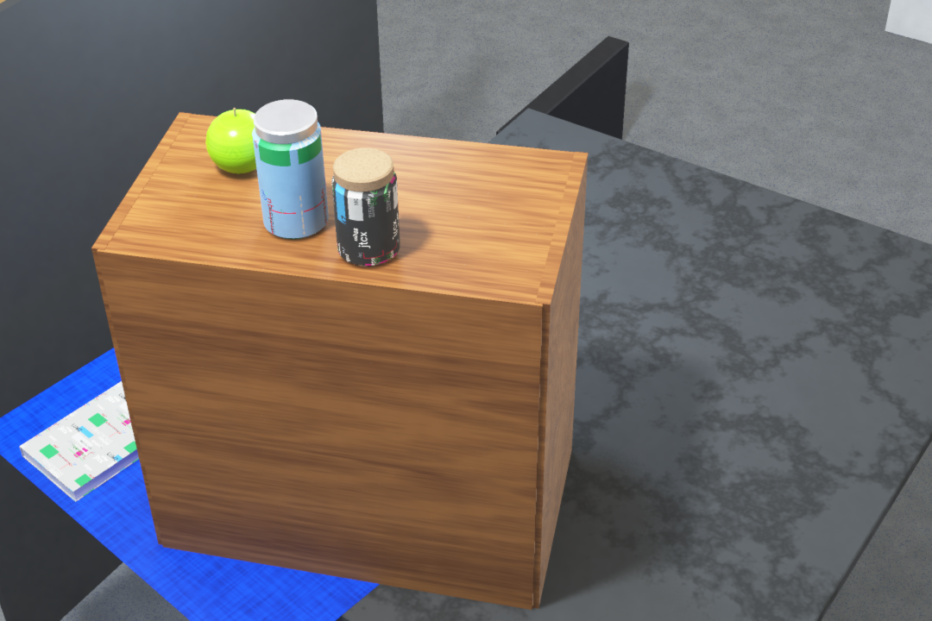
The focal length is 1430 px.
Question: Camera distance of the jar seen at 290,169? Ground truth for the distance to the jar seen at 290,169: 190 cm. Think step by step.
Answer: Depth ≈ 190.0 cm (as stated)
There's nothing to calculate: the depth is 190.0 cm.
